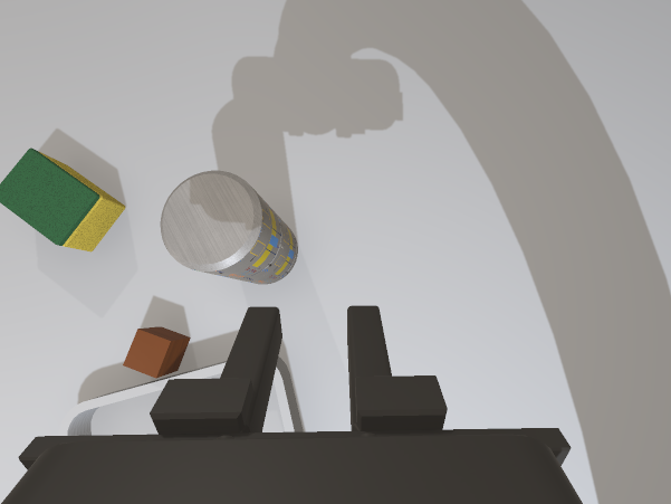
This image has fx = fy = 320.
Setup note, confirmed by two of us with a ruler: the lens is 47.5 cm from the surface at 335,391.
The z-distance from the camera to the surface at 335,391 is 47.5 cm.
